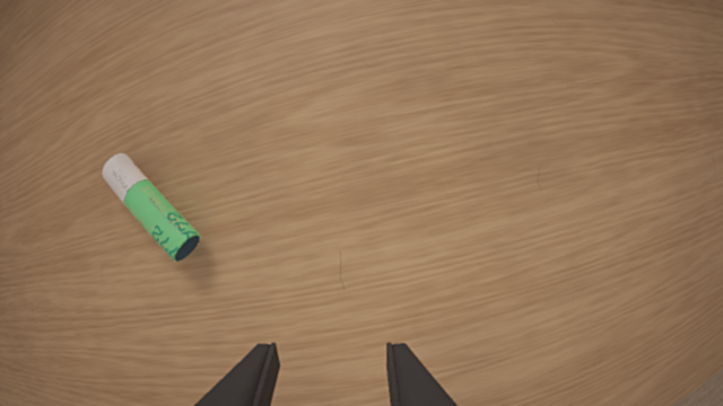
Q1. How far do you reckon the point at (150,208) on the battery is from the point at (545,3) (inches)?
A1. 9.1in.

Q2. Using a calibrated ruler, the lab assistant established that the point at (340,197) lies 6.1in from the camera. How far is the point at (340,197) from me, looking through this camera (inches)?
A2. 6.1in.

